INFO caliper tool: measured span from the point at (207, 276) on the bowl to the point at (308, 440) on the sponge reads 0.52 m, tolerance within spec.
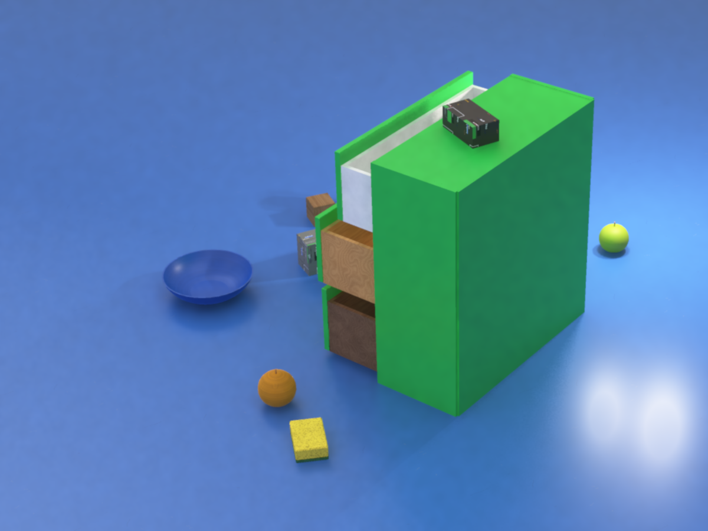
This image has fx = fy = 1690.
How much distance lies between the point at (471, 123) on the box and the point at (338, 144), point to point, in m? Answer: 0.88 m
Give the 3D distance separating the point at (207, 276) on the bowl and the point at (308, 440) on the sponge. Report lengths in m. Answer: 0.52 m
